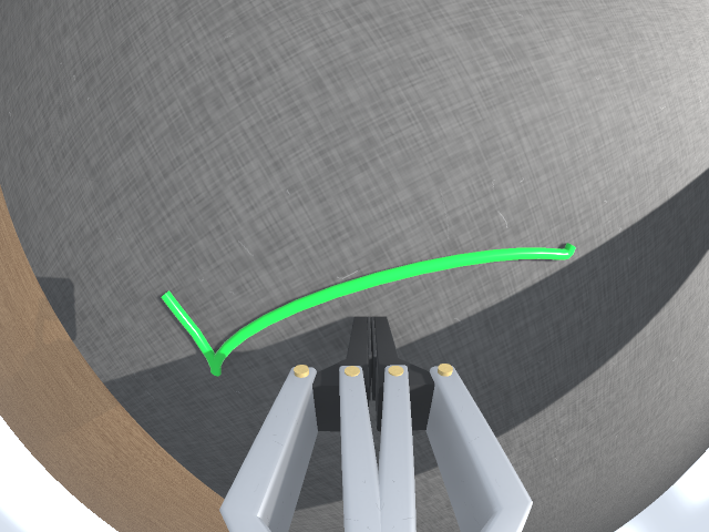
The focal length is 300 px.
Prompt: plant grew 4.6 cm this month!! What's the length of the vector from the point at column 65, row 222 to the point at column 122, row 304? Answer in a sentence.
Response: From the point at column 65, row 222 to the point at column 122, row 304 it is 5.8 cm.

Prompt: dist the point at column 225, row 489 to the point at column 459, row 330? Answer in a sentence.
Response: From the point at column 225, row 489 to the point at column 459, row 330 it is 20.4 cm.

